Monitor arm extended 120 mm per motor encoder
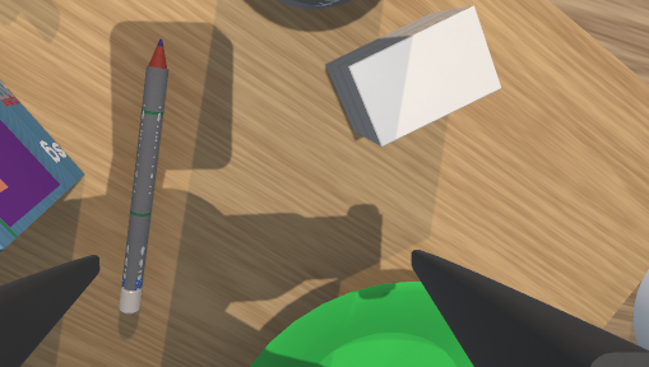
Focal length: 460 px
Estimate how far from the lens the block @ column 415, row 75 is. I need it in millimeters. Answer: 149
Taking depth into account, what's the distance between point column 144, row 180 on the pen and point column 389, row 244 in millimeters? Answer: 103
